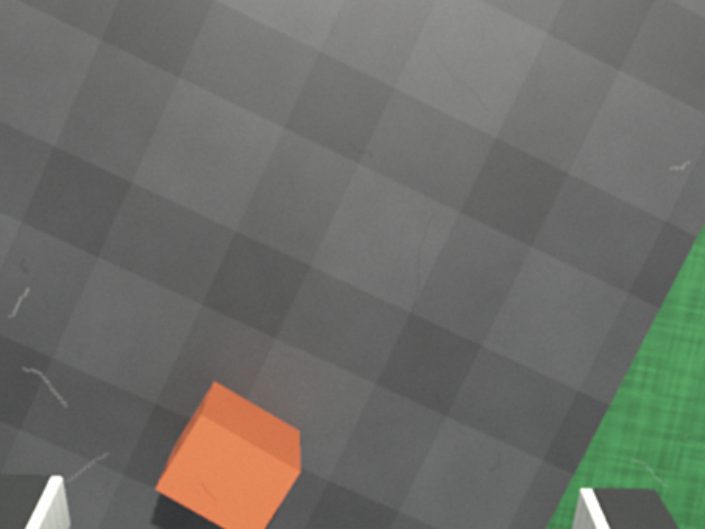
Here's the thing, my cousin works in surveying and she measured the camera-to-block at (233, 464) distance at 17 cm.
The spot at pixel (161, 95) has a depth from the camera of 18 cm.
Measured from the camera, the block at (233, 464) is 17 cm away.
